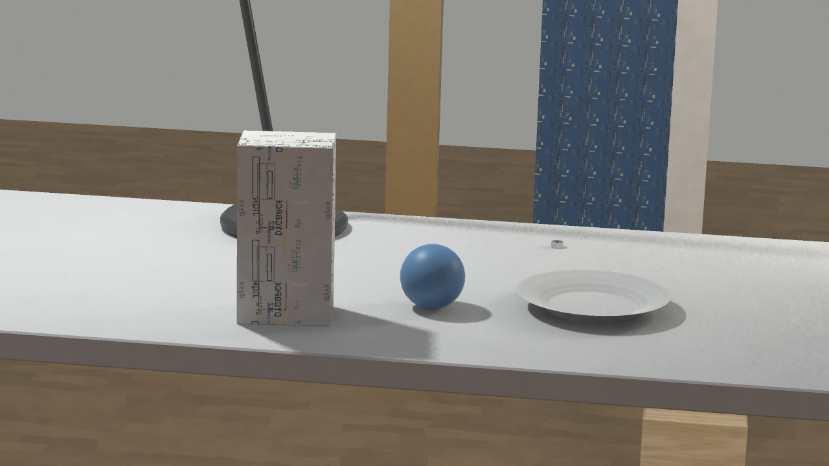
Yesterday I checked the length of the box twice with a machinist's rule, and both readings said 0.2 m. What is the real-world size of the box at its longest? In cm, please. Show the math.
True span = 20.0 cm (from the question)
No estimate is needed, so the answer is 20.0 cm.
